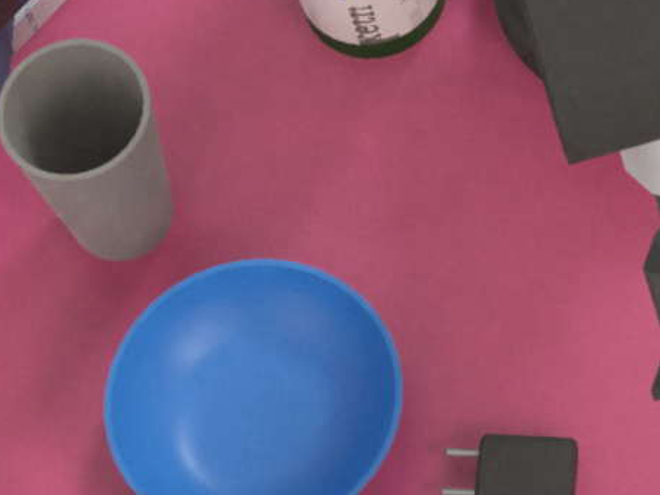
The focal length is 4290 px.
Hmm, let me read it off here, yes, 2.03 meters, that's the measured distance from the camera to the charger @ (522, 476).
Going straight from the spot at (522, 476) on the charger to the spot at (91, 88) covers 0.28 meters.
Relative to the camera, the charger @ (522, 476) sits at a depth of 2.03 meters.
